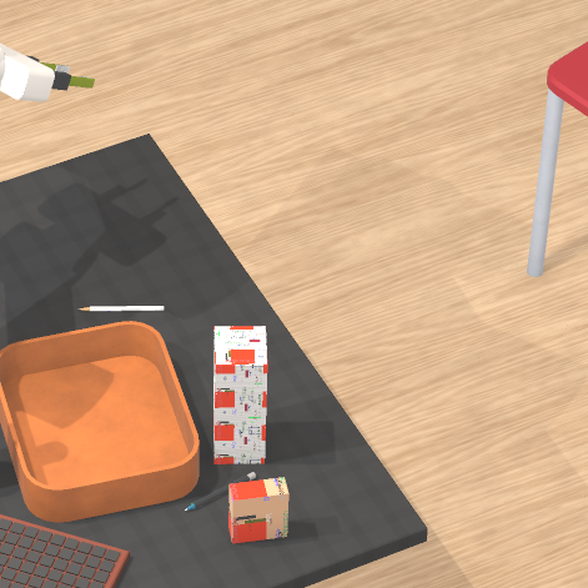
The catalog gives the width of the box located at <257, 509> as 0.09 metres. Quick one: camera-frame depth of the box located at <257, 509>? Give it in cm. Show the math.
Real size ≈ 9.0 cm (from the question)
Opposite edges: (228, 514), (287, 506)
Size in pixels = √((287 - 228)² + (514 - 506)²) = 60 px
Focal length ≈ 2980 px
Distance from the camera = focal length · real size / size in pixels = 2980 · 9.0 / 60 = 447.0 cm
